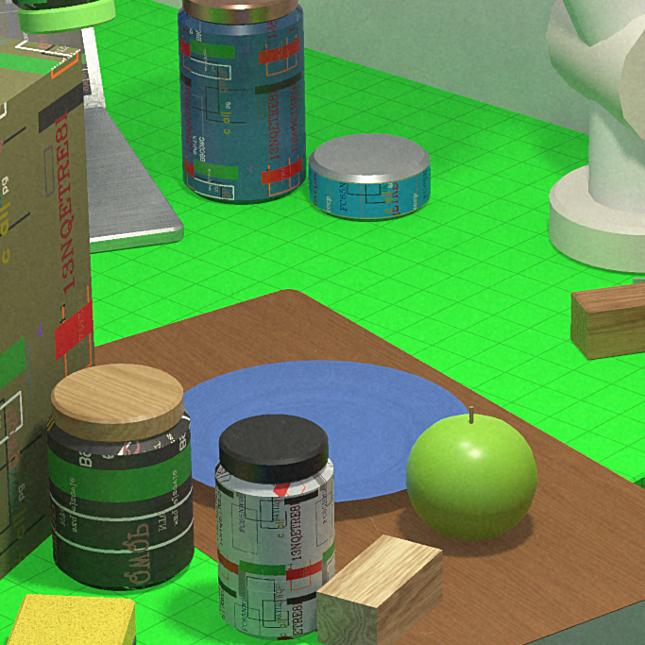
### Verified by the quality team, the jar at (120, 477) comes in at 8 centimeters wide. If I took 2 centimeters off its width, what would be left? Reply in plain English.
Going by the figure you gave, it's 6 centimeters.

